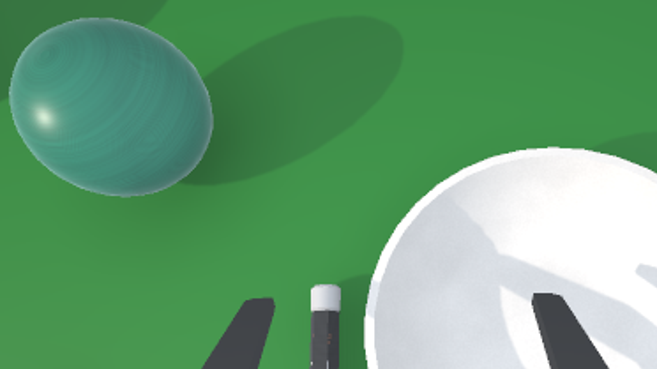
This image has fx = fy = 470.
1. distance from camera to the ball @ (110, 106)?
6.8in.
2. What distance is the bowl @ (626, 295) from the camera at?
5.5in.
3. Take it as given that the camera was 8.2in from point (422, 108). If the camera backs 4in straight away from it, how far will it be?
12.2in.
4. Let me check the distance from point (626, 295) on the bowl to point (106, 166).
7.6in.
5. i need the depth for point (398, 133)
8.2in.
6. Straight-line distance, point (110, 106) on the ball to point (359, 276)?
4.2in.
